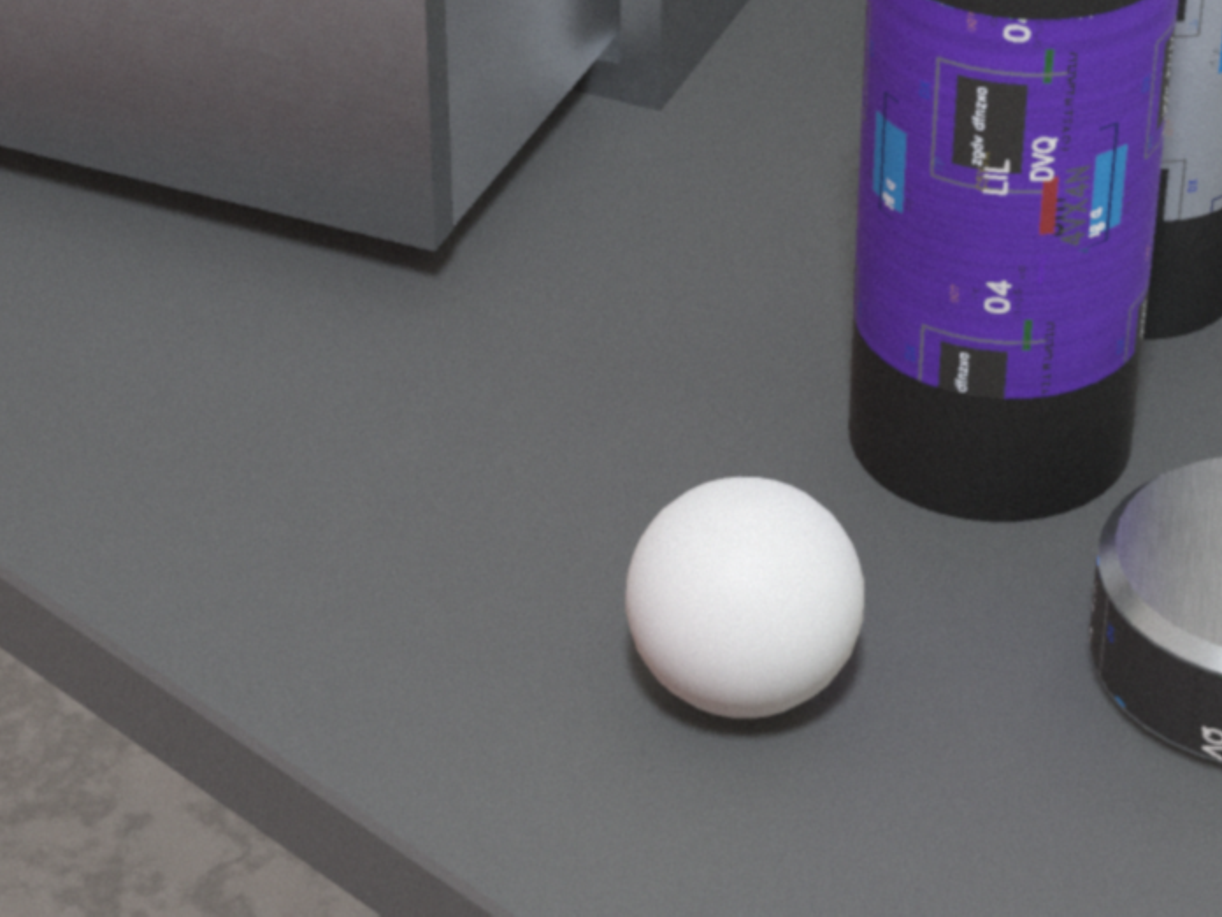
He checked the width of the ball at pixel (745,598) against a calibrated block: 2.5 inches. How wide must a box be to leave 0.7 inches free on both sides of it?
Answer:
3.9 inches.
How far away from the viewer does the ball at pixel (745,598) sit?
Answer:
34.8 inches.
